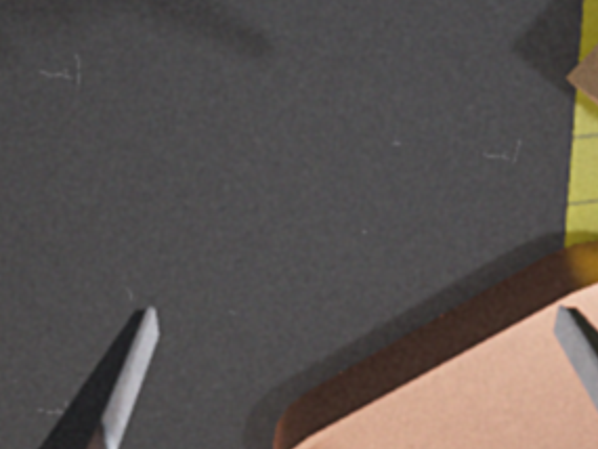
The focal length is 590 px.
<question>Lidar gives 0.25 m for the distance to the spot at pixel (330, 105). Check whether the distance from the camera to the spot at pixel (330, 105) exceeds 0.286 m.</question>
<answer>No</answer>
